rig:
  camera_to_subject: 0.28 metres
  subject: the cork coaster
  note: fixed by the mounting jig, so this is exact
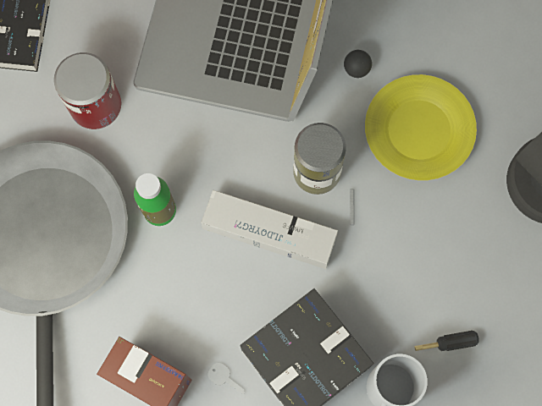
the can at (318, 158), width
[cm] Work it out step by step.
Depth ≈ 131.3 cm
Edge pixels: (294, 156), (343, 161)
Size in the image = sqrt((343 - 294)^2 + (161 - 156)^2) = 49 px
Focal length ≈ 1030 px
Actual size = depth * size in the image / focal length = 131.3 * 49 / 1030 = 6.2 cm
